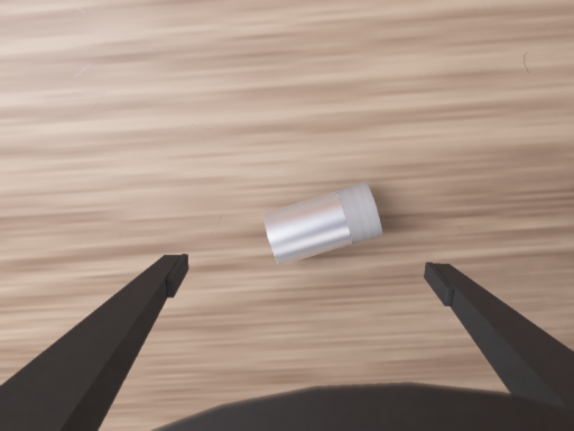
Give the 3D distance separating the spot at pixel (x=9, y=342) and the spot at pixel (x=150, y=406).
8.5 centimeters.
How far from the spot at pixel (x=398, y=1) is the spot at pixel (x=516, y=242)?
12.9 centimeters.
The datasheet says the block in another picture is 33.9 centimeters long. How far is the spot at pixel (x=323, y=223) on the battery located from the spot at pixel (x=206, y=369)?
11.3 centimeters.
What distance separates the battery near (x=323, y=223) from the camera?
19.1 centimeters.
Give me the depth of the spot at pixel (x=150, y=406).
24.7 centimeters.
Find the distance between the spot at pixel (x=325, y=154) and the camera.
20.9 centimeters.
